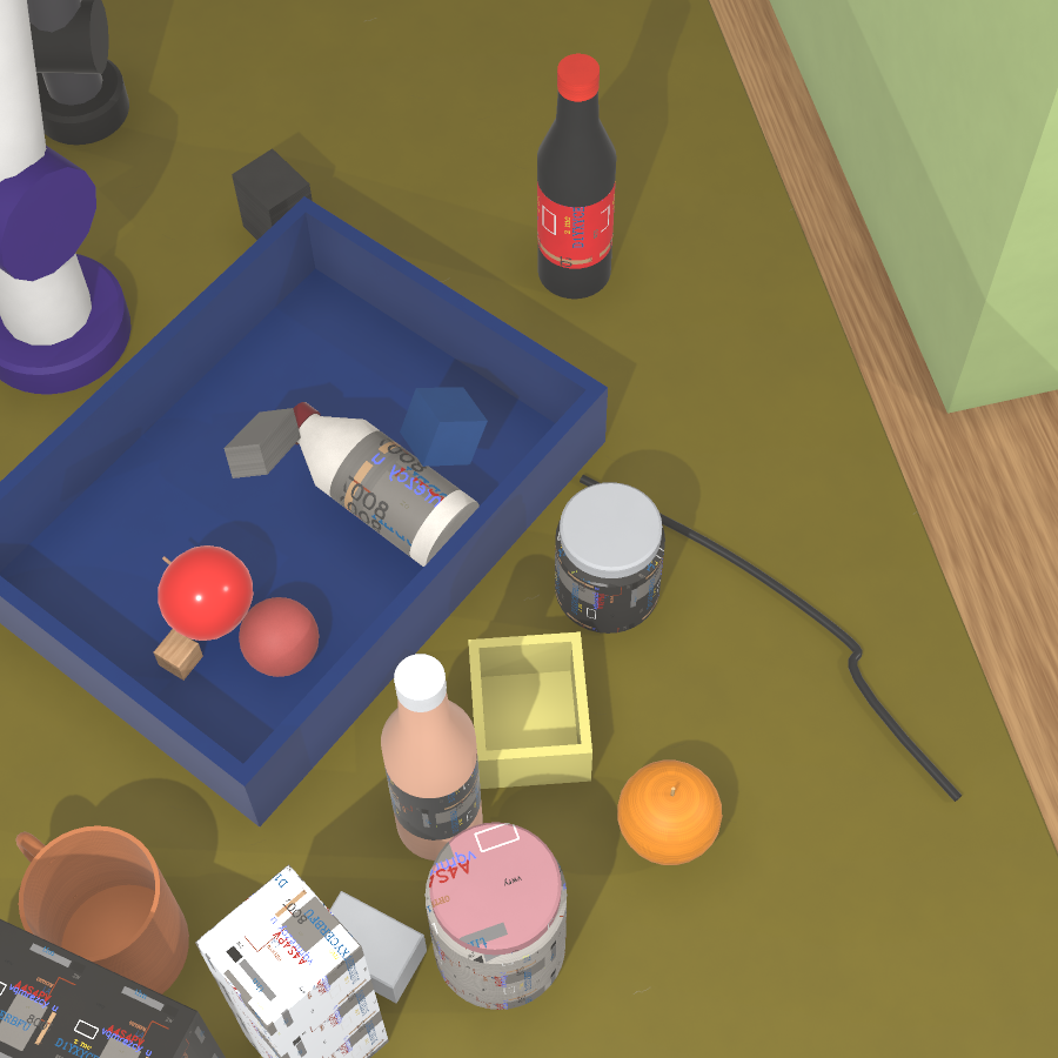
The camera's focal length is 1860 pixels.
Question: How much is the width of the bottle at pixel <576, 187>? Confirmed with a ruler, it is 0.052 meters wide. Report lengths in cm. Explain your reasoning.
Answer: Actual size ~ 5.2 cm (given)
Answer: 5.2 cm
